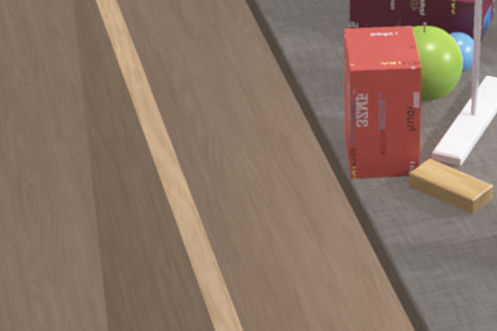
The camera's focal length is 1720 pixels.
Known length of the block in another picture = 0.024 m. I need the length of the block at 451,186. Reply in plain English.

The overall length of the block at 451,186 works out to 0.08 m.

